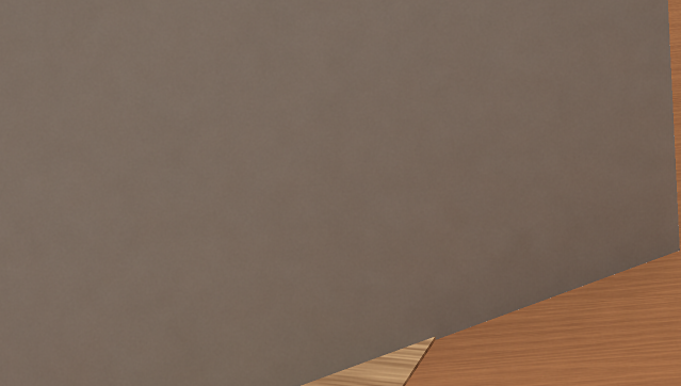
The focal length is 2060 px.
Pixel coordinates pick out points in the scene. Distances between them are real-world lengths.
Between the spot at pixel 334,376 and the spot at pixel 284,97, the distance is 11 cm.
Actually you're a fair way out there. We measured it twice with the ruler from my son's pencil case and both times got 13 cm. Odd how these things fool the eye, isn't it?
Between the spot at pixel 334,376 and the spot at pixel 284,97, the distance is 13 cm.
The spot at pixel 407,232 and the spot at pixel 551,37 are 10 cm apart.
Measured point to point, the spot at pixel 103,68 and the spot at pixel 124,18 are 2 cm apart.
